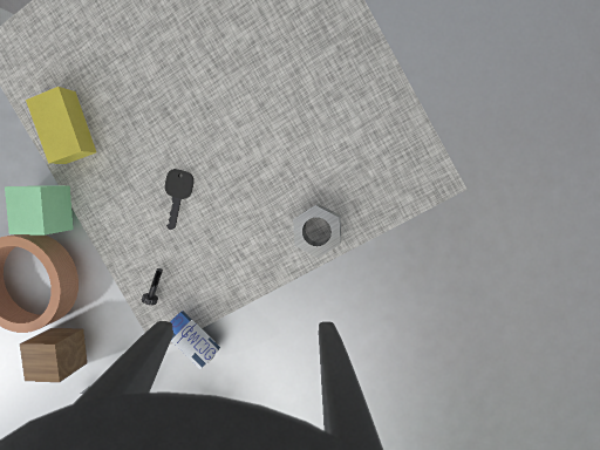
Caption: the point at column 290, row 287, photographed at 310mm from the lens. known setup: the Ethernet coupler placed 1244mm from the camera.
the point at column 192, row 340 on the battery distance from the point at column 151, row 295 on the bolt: 53mm
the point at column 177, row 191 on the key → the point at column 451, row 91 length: 223mm
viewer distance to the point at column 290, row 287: 310mm
